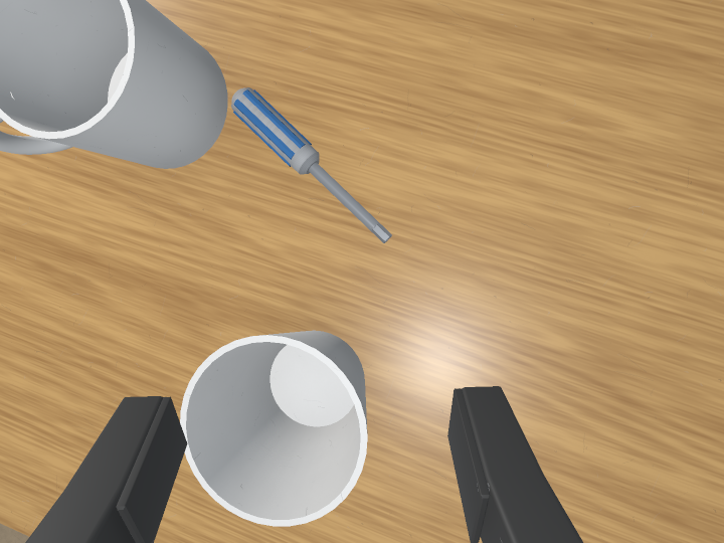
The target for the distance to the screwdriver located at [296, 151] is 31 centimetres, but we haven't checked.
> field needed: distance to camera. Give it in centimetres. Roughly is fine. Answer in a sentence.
The screwdriver located at [296, 151] has a depth from the camera of 25 centimetres.
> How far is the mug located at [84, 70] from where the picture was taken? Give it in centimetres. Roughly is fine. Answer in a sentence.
The distance between the lens and the mug located at [84, 70] is 26 centimetres.
